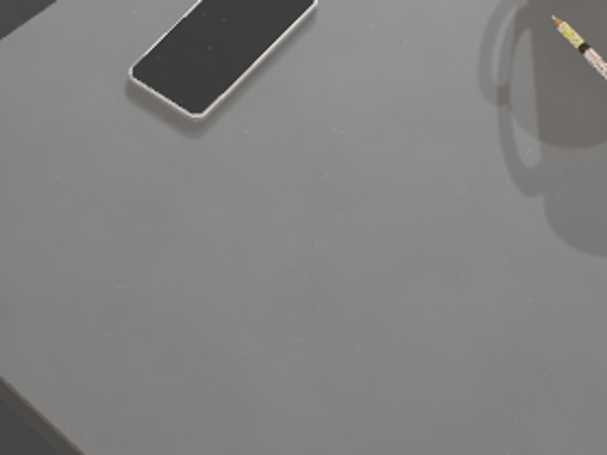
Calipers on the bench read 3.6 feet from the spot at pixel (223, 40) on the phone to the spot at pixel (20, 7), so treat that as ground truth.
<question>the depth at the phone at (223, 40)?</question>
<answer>approximately 11.4 feet</answer>
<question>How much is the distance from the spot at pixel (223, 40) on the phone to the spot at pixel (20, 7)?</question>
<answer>3.6 feet</answer>
